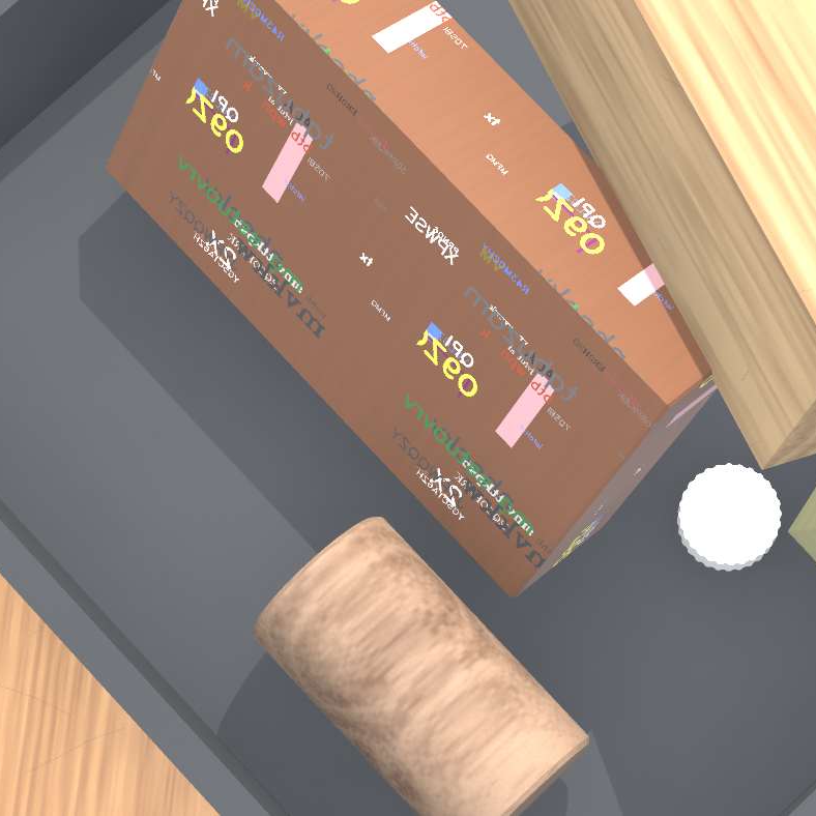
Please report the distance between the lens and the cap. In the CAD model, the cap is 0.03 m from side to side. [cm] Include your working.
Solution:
Real span ≈ 3.0 cm (given)
Edge pixels: (680, 501), (776, 533)
Span in pixels = √((776 - 680)² + (533 - 501)²) = 101 px
Focal length ≈ 2670 px
Distance from the camera = focal length × real span / span in pixels = 2670 × 3.0 / 101 = 79.3 cm
